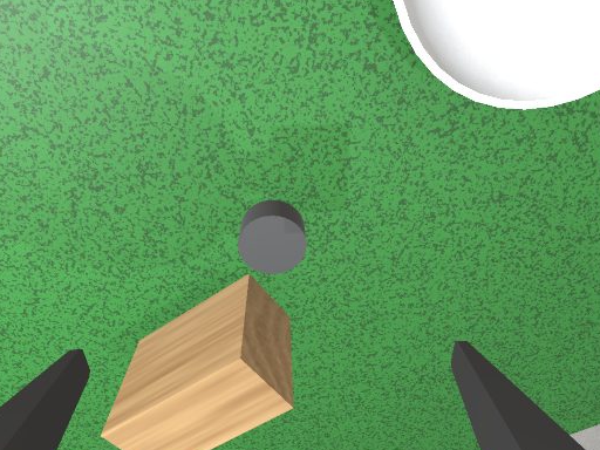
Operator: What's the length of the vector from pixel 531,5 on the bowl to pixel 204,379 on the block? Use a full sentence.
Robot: Measured in 3D, the distance from pixel 531,5 on the bowl to pixel 204,379 on the block is 19.8 cm.
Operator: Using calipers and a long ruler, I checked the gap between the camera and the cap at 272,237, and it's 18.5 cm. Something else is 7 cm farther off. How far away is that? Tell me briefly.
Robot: It works out to 25.5 cm.
